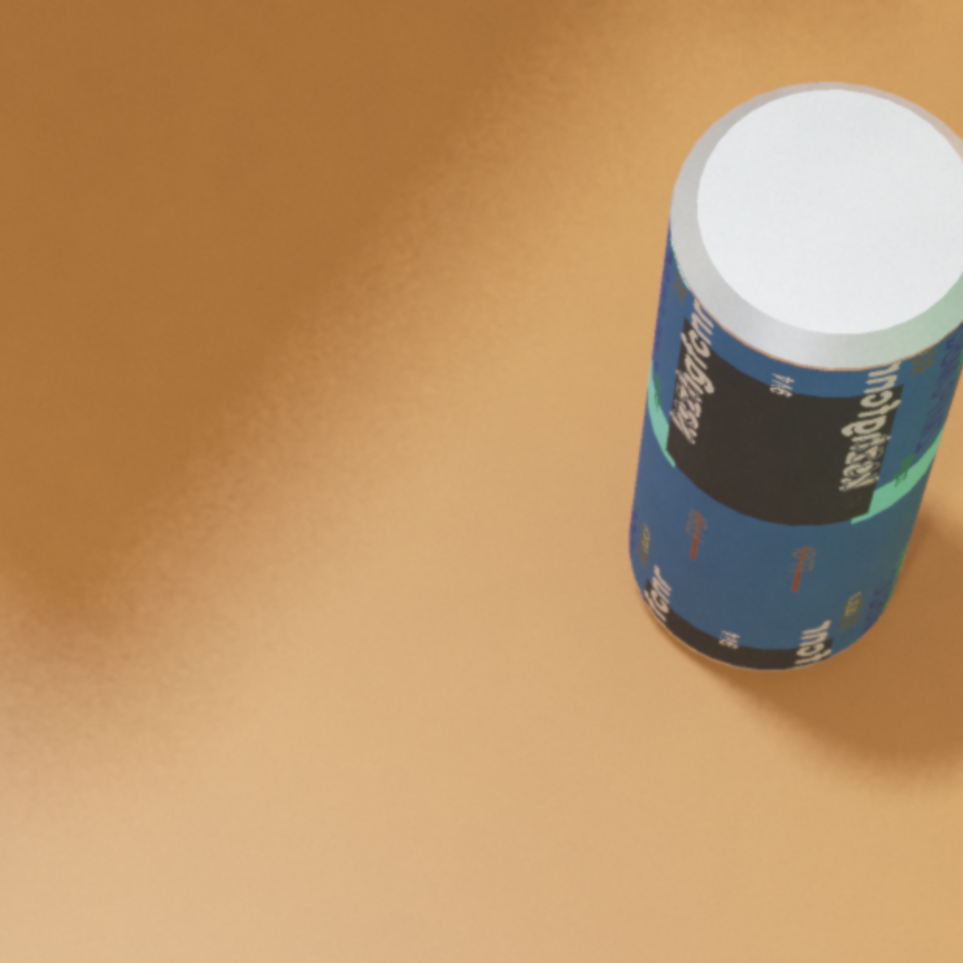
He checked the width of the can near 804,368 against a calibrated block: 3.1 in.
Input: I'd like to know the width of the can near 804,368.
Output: 3.1 in
